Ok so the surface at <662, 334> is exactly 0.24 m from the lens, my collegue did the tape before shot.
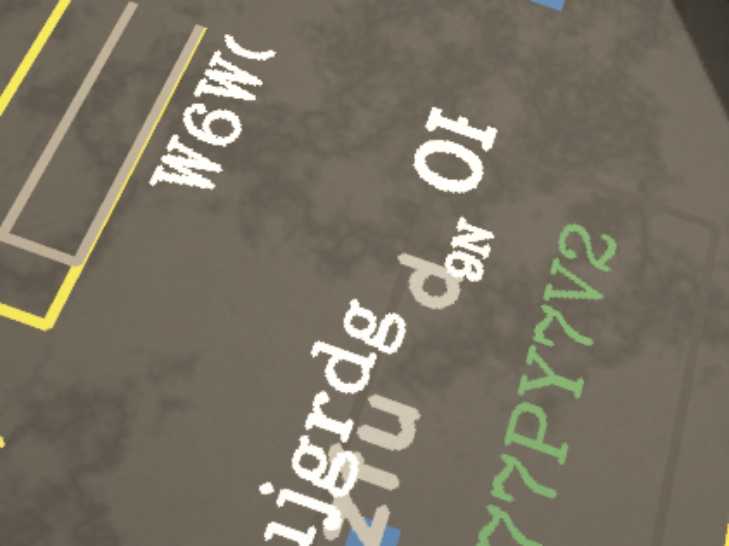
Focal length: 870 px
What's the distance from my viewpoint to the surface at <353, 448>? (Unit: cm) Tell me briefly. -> The surface at <353, 448> has a depth from the camera of 21.8cm.
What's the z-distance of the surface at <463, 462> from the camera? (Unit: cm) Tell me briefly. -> Measured from the camera, the surface at <463, 462> is 22cm away.
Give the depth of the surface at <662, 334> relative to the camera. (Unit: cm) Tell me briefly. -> Seen from the camera, the surface at <662, 334> lies at a depth of 24cm.
